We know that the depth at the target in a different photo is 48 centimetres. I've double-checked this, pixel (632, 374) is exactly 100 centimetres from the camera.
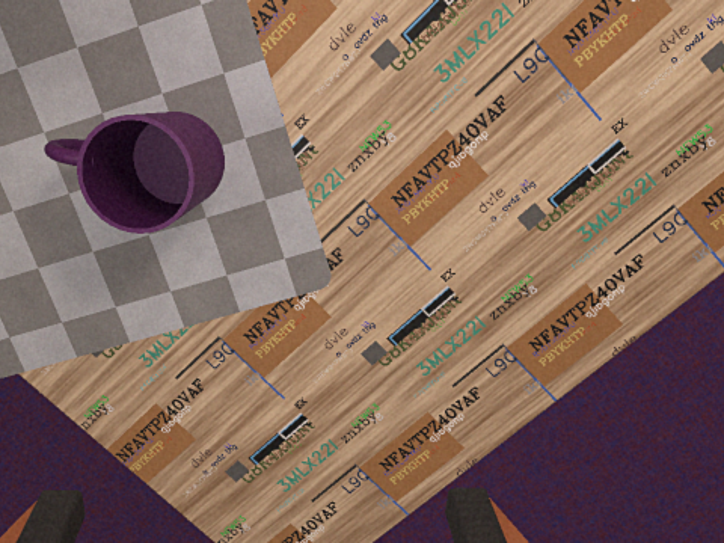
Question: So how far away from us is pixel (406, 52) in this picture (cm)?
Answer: 34.4

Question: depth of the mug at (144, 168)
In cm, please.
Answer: 35.3

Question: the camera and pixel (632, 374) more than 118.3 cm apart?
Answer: No

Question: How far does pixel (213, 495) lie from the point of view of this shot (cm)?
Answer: 42

